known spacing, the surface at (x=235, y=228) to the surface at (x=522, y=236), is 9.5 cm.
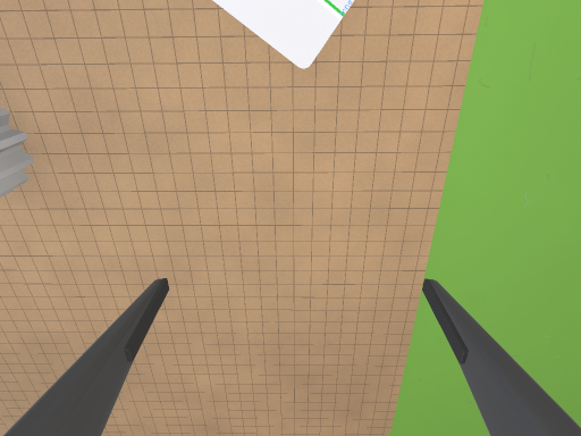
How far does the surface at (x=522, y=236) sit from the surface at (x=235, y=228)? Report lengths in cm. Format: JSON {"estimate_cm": 9.5}
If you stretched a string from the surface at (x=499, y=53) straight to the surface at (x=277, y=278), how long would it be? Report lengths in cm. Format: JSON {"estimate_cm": 9.3}
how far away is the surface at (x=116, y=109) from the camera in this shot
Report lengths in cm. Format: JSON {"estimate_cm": 9.7}
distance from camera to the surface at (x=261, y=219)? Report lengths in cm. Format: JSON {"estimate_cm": 11.3}
